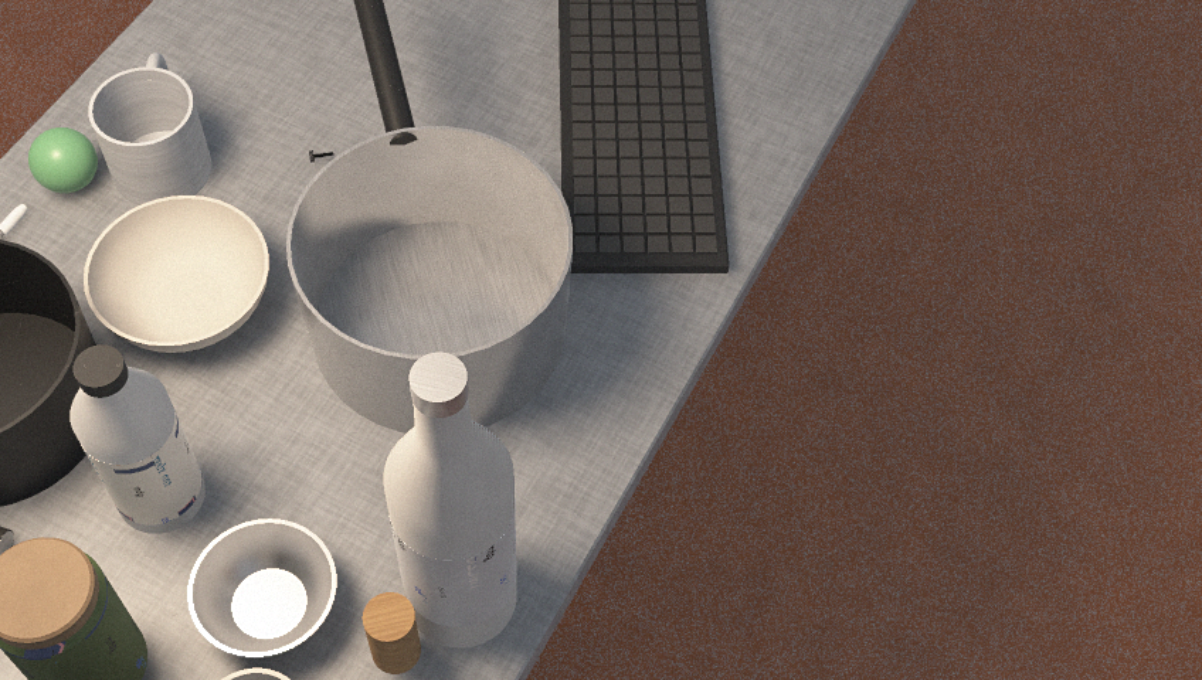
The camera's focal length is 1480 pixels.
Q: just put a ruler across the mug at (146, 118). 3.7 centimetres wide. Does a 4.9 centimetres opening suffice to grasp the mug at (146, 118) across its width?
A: Yes
